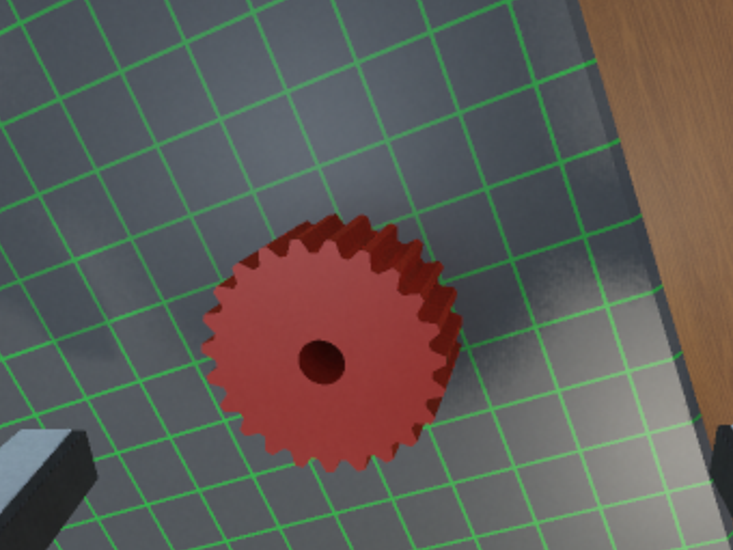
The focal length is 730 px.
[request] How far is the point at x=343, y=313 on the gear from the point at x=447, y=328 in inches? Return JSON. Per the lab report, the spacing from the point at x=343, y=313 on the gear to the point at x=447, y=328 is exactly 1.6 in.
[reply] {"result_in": 1.6}
